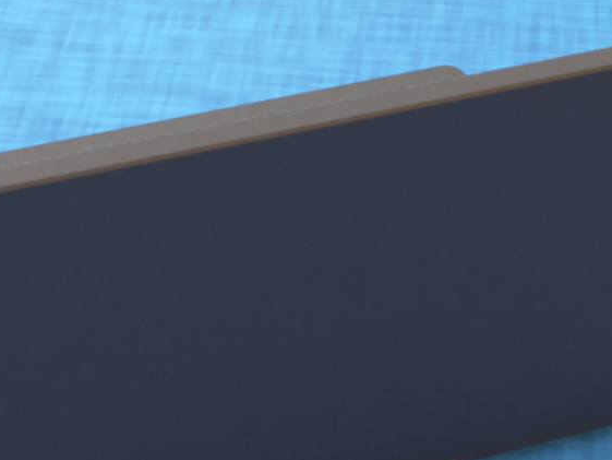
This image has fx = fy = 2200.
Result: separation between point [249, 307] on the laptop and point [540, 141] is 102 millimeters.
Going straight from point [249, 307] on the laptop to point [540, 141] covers 102 millimeters.
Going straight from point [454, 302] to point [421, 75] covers 286 millimeters.
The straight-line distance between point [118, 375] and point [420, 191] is 111 millimeters.
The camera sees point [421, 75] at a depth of 975 millimeters.
